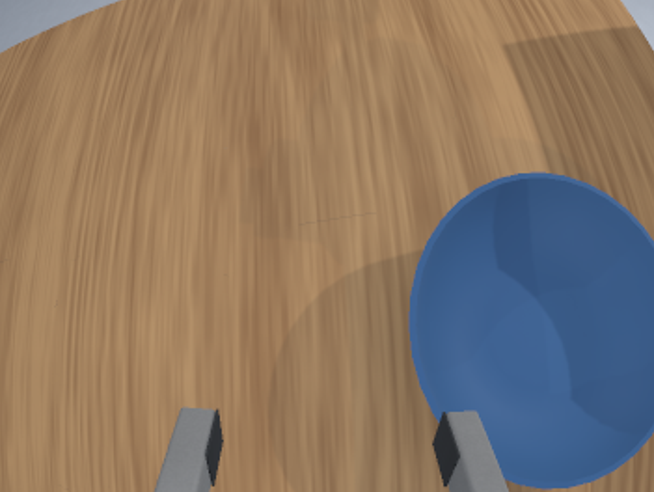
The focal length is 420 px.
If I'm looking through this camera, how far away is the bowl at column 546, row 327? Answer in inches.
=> 7.6 inches
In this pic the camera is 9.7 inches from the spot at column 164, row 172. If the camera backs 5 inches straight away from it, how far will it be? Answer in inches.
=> 14.7 inches
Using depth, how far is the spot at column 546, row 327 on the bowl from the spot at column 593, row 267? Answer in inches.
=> 1.7 inches
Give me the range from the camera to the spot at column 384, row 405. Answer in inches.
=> 7.5 inches
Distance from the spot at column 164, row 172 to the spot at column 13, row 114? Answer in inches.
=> 7.8 inches
